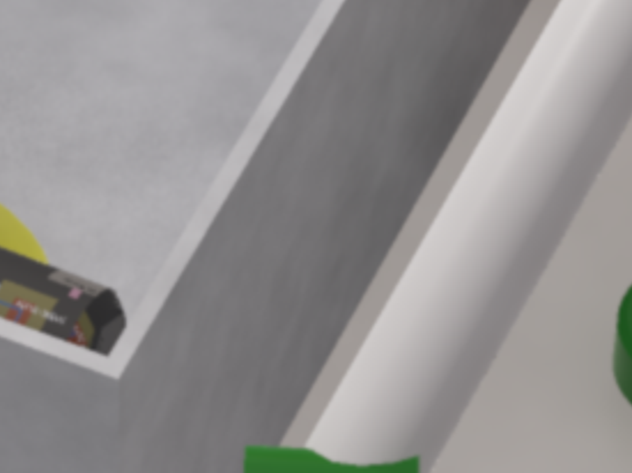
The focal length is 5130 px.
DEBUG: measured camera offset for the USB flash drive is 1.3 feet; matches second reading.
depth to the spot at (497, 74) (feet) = 7.3
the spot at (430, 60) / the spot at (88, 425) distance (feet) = 1
